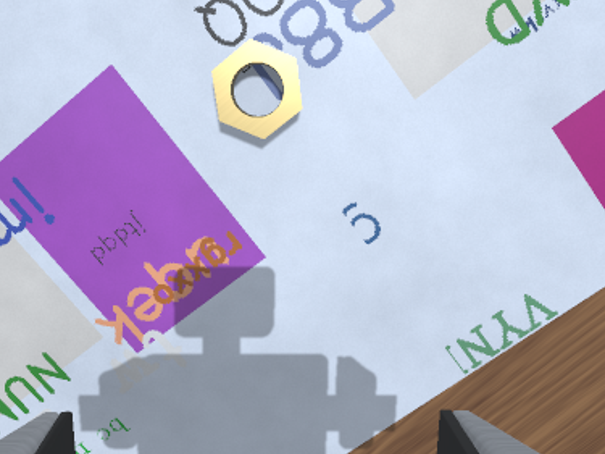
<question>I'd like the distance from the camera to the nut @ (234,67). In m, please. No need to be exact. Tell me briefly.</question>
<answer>The nut @ (234,67) sits about 0.22 m away.</answer>
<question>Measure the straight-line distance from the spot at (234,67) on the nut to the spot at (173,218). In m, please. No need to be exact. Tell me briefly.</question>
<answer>About 0.07 m apart.</answer>
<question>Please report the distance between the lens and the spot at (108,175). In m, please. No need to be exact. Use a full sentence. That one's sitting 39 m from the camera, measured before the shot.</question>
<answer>I think there's been a mix-up: it looks like 0.25 m, not 39 m.</answer>
